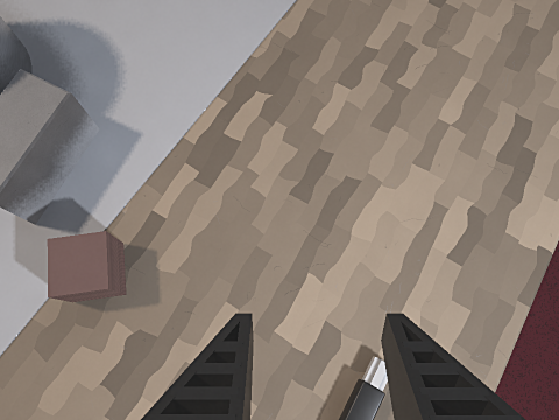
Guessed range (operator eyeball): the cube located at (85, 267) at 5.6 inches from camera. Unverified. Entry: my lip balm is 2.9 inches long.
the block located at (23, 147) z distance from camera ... 9.6 inches.
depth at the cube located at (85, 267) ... 9.6 inches.
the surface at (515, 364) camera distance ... 38.3 inches.
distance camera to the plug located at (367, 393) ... 9.8 inches.
